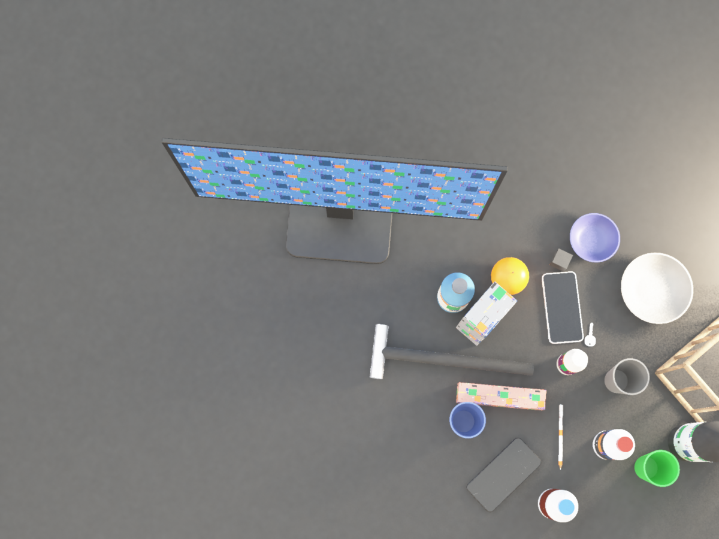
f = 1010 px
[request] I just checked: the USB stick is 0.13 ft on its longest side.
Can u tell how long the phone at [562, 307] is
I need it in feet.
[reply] 0.5 ft.
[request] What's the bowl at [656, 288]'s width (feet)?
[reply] 0.5 ft.
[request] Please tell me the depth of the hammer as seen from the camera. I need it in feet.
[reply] 6.8 ft.
